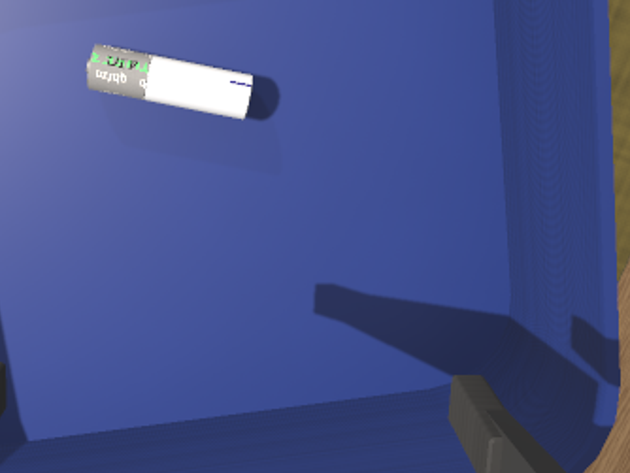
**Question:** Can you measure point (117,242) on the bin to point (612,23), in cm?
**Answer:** 17.9

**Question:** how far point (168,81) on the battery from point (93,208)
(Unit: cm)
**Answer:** 5.3

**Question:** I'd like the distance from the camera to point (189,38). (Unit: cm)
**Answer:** 23.1

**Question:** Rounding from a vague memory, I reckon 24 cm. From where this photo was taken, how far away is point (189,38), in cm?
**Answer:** 23.1

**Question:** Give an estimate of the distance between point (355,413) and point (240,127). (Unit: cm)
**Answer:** 10.5

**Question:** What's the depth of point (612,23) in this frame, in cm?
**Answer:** 25.1

